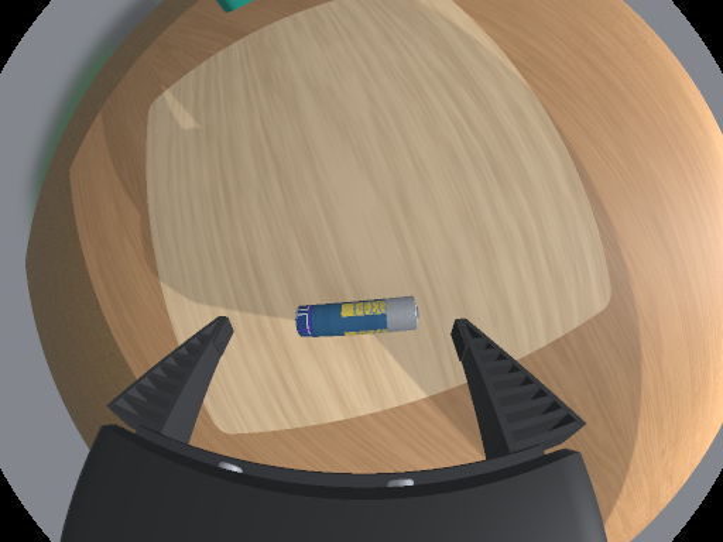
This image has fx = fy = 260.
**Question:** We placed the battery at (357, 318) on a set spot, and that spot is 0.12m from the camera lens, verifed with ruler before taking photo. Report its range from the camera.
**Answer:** 0.12m

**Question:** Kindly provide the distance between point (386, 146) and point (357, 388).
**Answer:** approximately 0.141m

